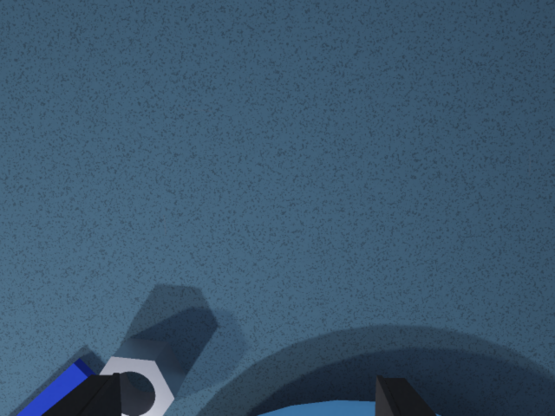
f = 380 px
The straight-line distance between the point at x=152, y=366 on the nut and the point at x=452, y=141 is 18.8 centimetres.
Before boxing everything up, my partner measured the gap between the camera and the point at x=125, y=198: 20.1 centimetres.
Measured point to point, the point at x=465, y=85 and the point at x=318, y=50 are 7.4 centimetres apart.
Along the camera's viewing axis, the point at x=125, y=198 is 20.1 centimetres out.
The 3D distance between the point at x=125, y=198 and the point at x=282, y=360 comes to 12.2 centimetres.
